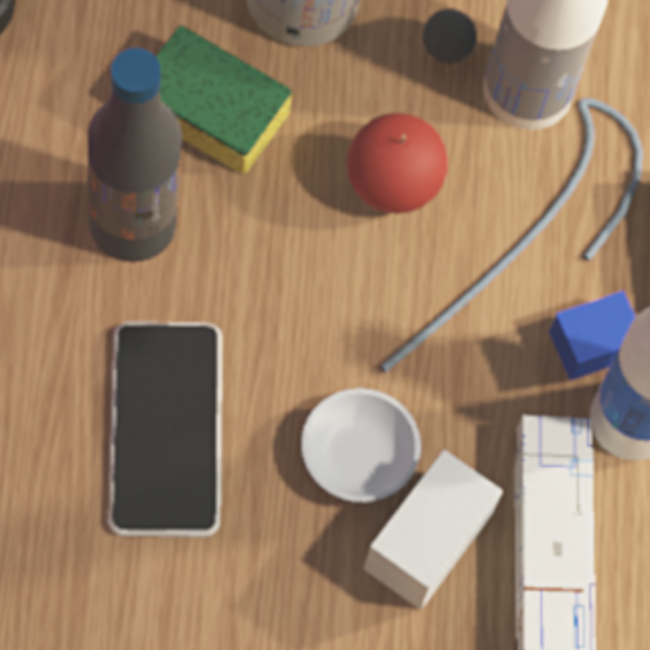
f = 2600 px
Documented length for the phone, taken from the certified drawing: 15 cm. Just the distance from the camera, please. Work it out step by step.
True size ≈ 15.0 cm (from the question)
Edge pixels: (165, 323), (165, 535)
Size in pixels = 535 − 323 = 212 px
Distance from the camera = focal length × true size ÷ size in pixels = 2600 × 15.0 ÷ 212 = 184.0 cm
